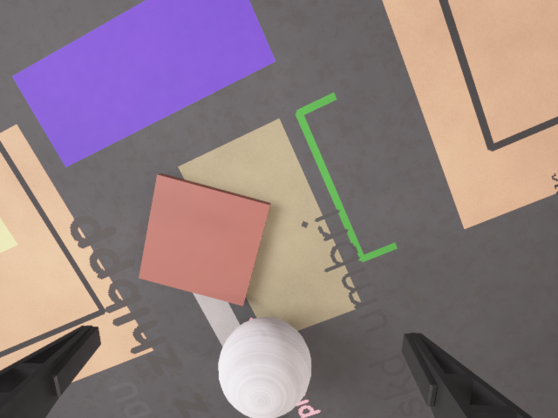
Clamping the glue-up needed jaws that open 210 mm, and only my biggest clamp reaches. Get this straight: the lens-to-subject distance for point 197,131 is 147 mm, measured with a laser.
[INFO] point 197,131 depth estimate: 147 mm
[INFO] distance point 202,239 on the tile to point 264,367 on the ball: 59 mm
